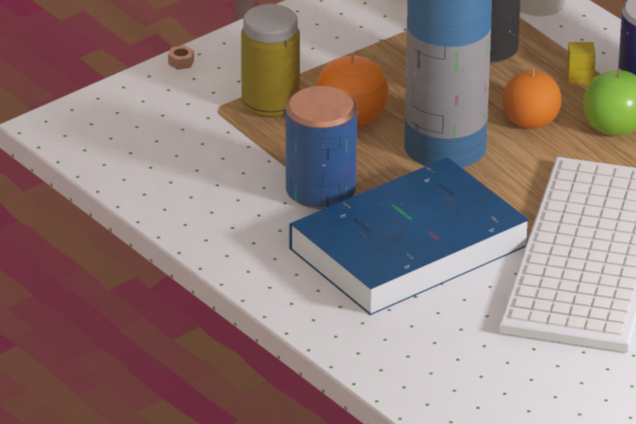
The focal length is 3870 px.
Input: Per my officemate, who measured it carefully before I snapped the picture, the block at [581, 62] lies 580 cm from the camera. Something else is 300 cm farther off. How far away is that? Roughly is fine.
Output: 880 cm
